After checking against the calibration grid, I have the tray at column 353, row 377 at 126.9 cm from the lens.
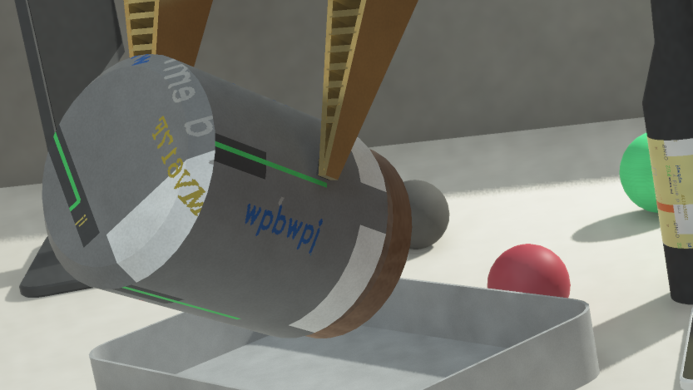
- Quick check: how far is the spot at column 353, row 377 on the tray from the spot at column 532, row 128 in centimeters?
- I get 75.1 cm.
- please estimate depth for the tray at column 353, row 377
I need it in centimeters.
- You said it's 126.9 cm.
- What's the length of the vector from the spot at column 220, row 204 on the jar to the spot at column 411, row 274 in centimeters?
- It comes to 90.1 cm.
